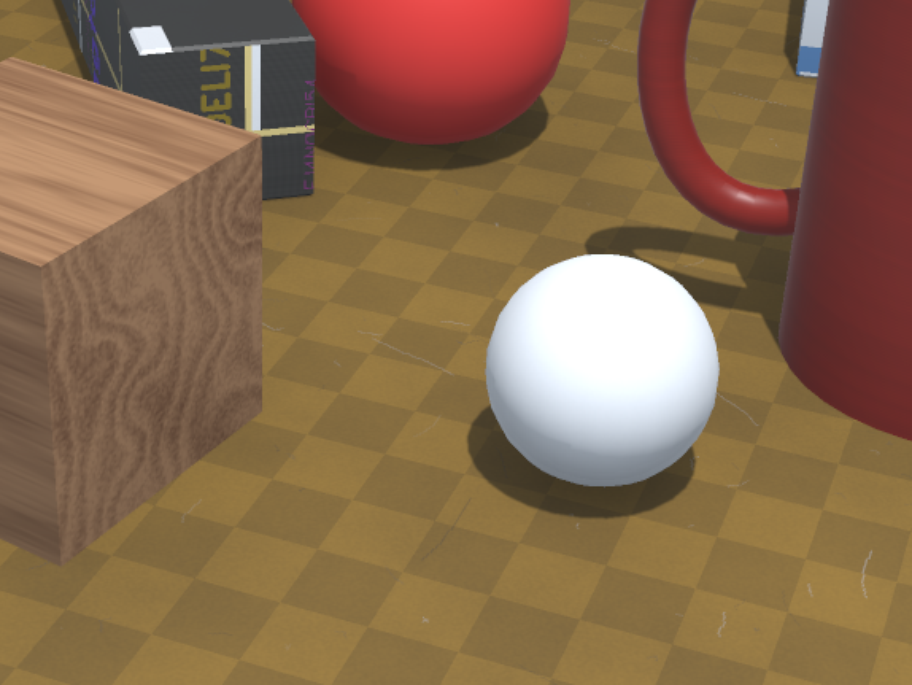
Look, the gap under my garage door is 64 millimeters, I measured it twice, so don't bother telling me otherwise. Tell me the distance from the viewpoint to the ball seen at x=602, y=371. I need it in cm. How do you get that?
True span ≈ 4.2 cm
Edge pixels: (486, 370), (718, 370)
Span in pixels = 718 - 486 = 232 px
Focal length ≈ 1960 px
Depth = focal length · true span / span in pixels = 1960 · 4.2 / 232 = 35.5 cm
